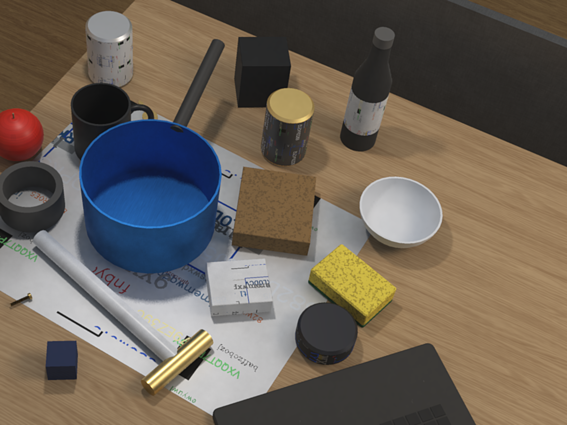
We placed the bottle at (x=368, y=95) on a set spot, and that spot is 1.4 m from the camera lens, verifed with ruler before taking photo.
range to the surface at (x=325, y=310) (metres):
1.28
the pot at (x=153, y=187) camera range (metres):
1.4
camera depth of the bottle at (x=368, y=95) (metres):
1.4
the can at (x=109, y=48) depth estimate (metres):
1.45
